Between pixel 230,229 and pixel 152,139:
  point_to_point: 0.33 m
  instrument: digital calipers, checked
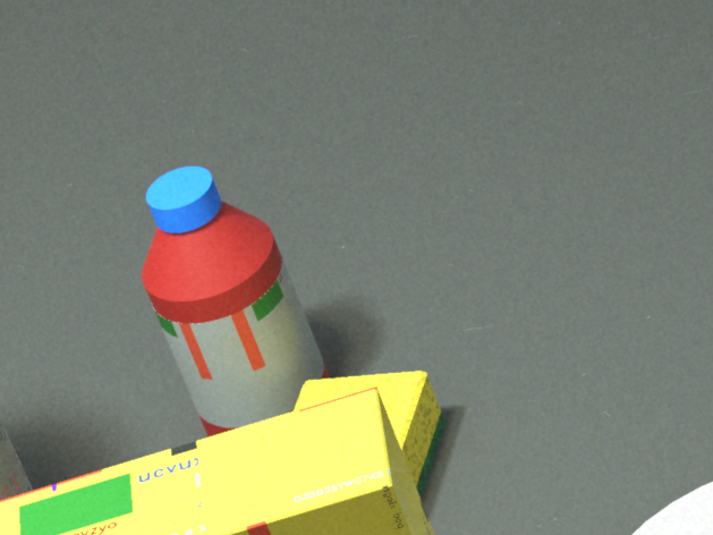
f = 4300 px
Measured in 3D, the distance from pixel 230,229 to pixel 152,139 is 0.33 m.
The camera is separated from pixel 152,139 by 2.49 m.
